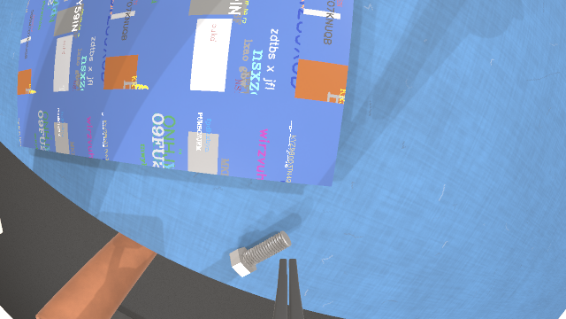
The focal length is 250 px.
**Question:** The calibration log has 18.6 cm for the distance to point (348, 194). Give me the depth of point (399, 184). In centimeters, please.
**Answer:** The camera is 18.4 cm from point (399, 184).

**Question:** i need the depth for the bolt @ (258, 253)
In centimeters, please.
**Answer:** 18.3 cm.

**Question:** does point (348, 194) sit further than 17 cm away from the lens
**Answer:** Yes

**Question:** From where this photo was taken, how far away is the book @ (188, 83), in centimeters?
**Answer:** Depth: 14.4 cm.

